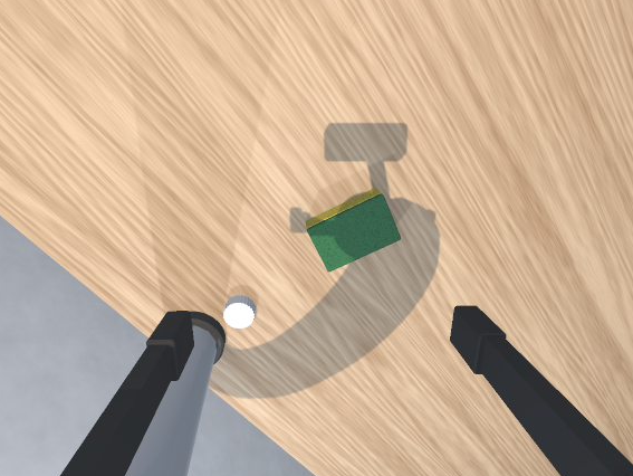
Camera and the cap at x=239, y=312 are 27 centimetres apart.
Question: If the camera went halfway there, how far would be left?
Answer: It works out to 13.5 centimetres.

